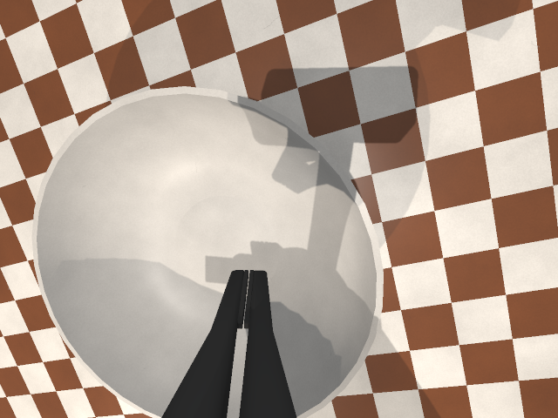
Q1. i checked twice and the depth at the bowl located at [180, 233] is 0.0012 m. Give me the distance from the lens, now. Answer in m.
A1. I think there's been a mix-up: it looks like 0.185 m, not 0.0012 m.

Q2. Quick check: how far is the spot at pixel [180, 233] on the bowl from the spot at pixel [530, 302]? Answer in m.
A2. Around 0.229 m.

